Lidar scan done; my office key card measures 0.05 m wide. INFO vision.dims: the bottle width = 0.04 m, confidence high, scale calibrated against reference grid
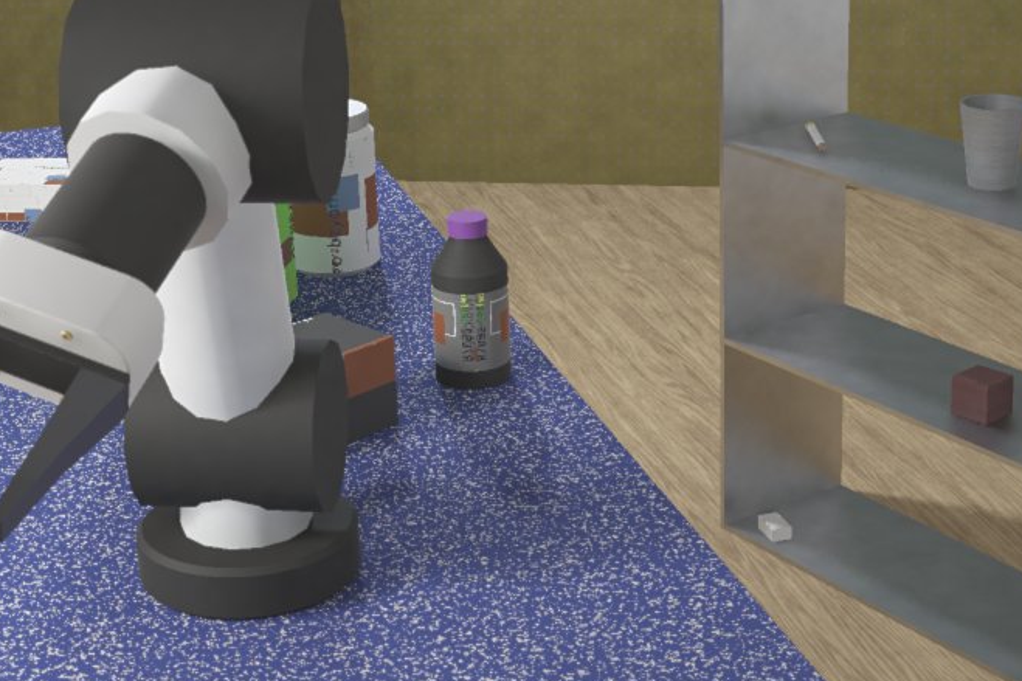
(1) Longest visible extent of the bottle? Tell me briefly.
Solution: 0.1 m.
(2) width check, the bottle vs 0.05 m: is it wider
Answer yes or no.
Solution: No
